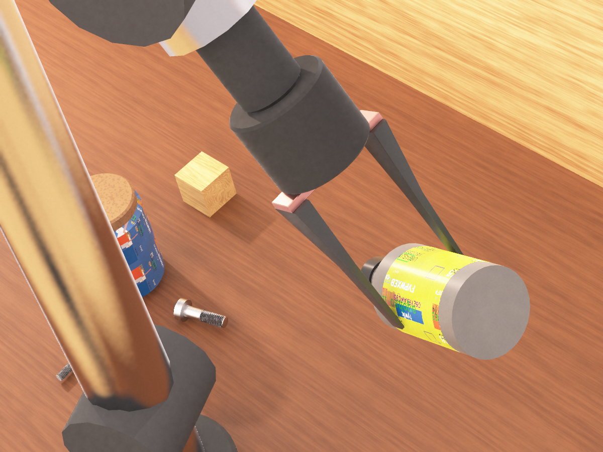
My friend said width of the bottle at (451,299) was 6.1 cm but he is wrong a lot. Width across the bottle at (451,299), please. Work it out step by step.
Depth ≈ 100.6 cm
Opposite edges: (428, 340), (459, 254)
Apparent size = √((459 − 428)² + (340 − 254)²) = 91 px
Focal length ≈ 1550 px
Real size = depth × apparent size ÷ focal length = 100.6 × 91 ÷ 1550 = 5.9 cm
